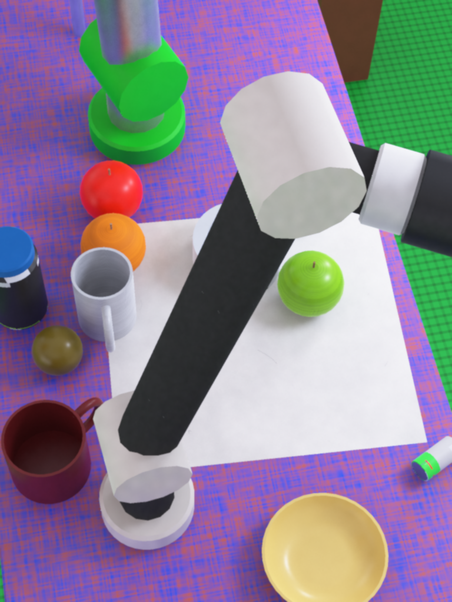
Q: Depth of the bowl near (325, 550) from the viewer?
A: Approximately 48 inches
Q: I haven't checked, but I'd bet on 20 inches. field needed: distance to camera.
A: Approximately 48 inches
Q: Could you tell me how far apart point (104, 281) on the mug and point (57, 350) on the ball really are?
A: Approximately 4.6 inches
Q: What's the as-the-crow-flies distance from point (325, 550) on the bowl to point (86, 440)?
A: Approximately 10.8 inches
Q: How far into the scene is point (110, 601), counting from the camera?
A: Approximately 46.8 inches
